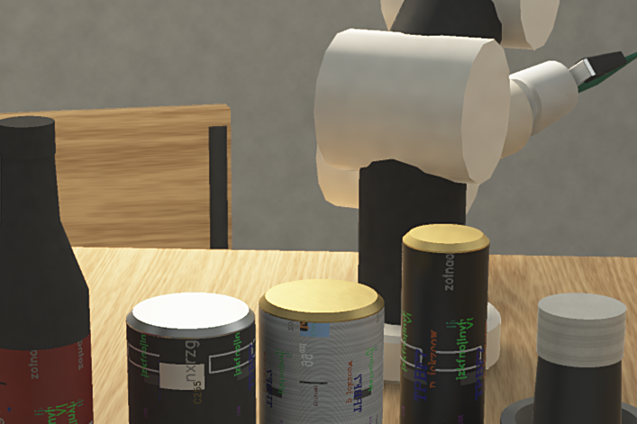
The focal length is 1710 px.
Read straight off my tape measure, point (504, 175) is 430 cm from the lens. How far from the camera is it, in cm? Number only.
430

